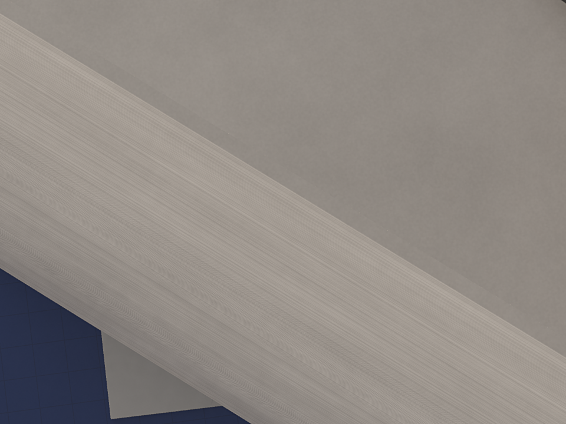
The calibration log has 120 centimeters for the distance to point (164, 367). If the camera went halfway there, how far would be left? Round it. 60 centimeters
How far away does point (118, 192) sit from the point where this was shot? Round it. approx. 74 centimeters
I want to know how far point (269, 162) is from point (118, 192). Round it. approx. 17 centimeters
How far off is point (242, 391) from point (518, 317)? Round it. approx. 52 centimeters
